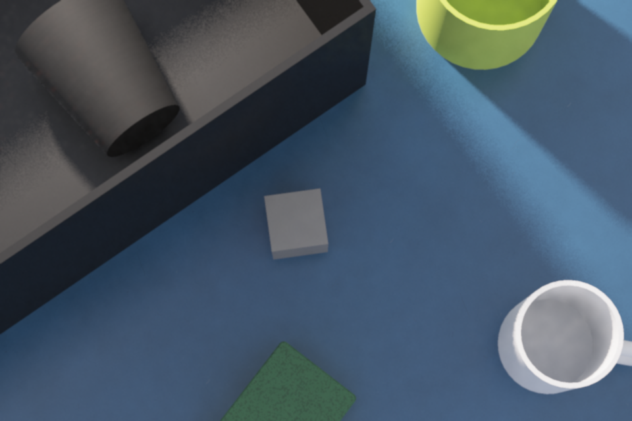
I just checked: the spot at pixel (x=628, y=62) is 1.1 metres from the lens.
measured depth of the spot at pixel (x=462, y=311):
1.066 metres
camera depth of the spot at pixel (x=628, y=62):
1.1 metres
